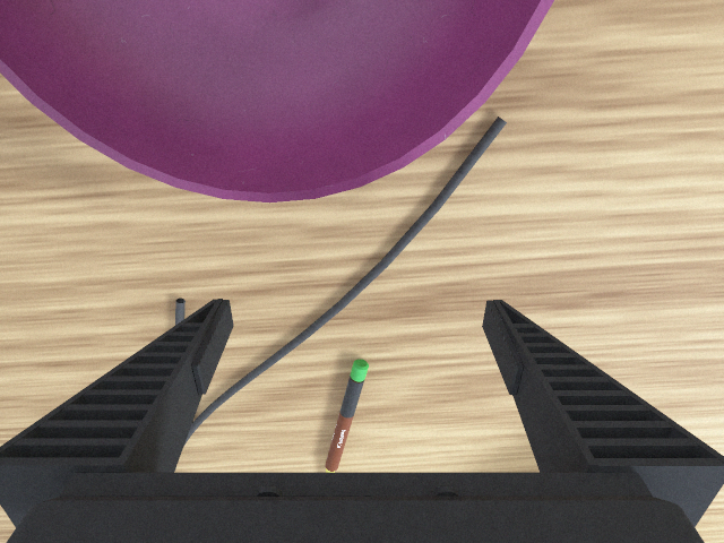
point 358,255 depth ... 191 millimetres
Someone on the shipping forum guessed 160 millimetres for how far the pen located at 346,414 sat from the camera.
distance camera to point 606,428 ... 99 millimetres
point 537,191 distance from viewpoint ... 177 millimetres
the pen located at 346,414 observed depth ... 229 millimetres
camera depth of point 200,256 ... 191 millimetres
